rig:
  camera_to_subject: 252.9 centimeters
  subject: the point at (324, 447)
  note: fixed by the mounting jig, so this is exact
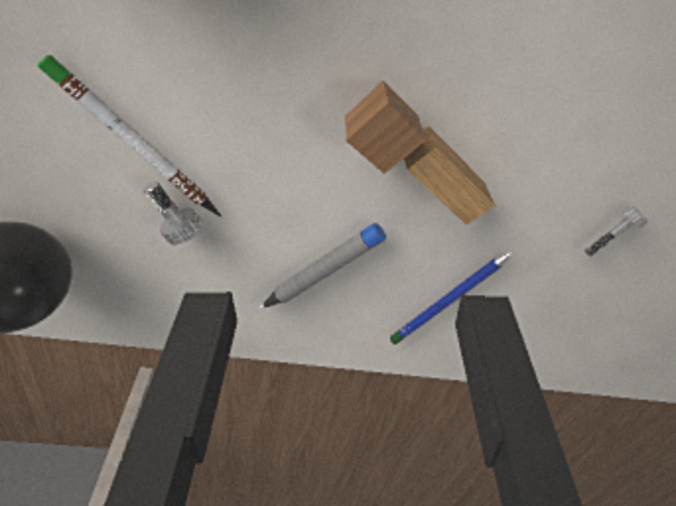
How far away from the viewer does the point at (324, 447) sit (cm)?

252.9 centimeters

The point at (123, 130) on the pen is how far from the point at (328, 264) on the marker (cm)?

17.9 centimeters

